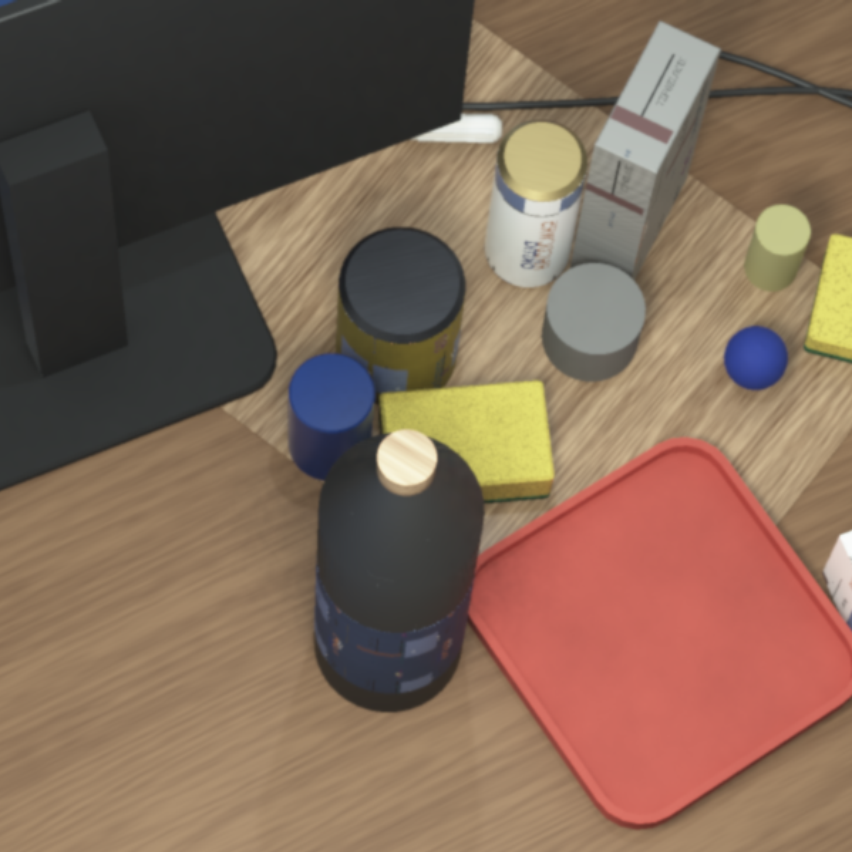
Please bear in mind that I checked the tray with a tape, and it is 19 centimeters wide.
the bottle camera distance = 177 centimeters
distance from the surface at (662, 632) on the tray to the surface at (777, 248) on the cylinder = 24 centimeters
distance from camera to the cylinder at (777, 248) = 206 centimeters
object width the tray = 19 centimeters
